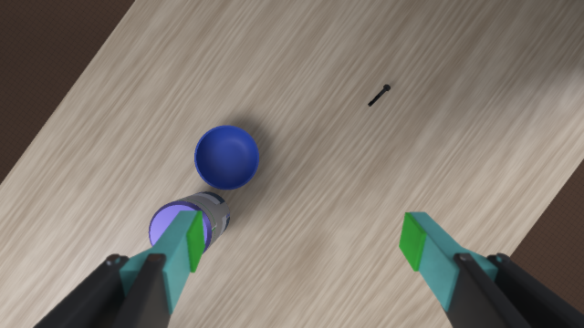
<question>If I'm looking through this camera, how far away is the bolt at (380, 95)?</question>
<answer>43.5cm</answer>
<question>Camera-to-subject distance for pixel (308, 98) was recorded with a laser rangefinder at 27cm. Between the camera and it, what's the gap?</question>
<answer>27cm</answer>
